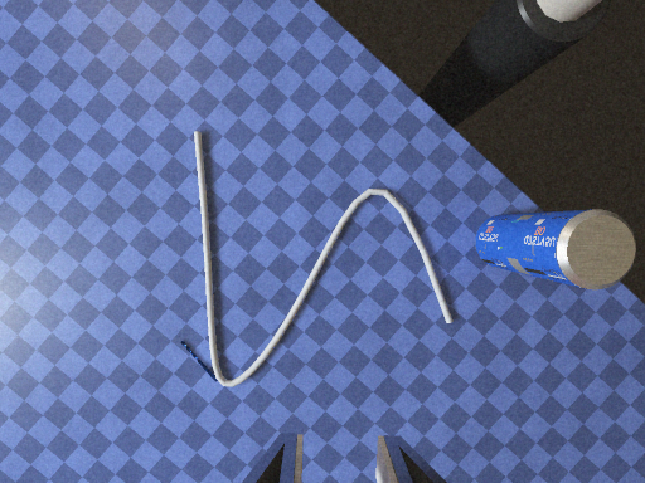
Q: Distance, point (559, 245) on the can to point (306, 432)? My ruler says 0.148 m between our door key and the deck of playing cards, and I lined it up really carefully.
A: 0.289 m
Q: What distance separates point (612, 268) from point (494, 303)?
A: 0.144 m
